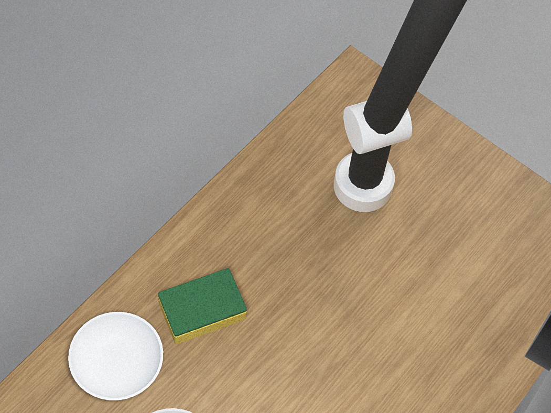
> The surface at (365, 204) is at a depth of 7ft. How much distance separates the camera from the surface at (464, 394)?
The depth is 6.6ft.
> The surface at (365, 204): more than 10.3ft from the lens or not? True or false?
false
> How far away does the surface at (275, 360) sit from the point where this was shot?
It's 6.6ft away.
